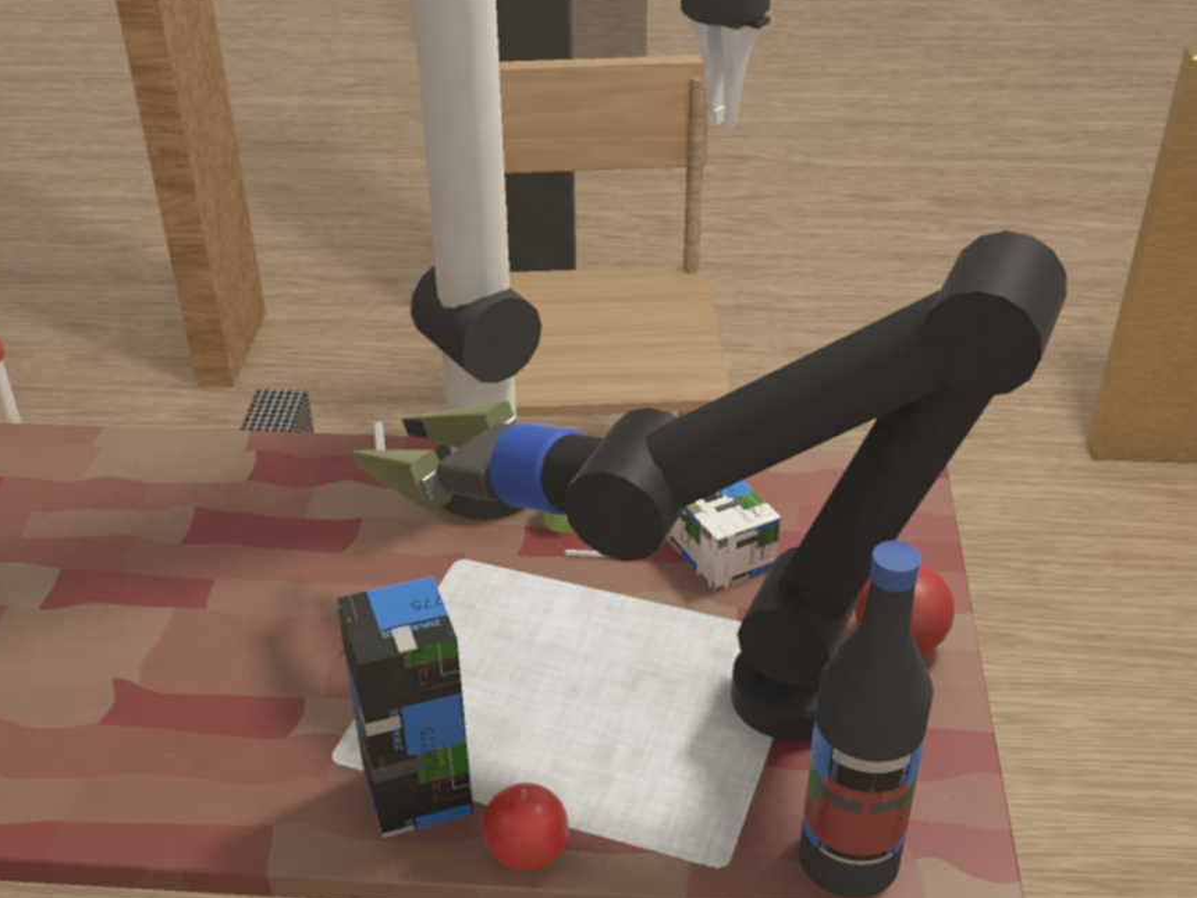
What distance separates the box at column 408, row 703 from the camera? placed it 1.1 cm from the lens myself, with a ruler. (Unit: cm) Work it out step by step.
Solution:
1.1 cm can't be right, so I'll go by the picture.
Real size ≈ 7.9 cm
Endpoints: (355, 715), (463, 698)
Size in the image = √((463 − 355)² + (715 − 698)²) = 109 px
Focal length ≈ 1520 px
Depth = focal length × real size / size in the image = 1520 × 7.9 / 109 = 110.2 cm
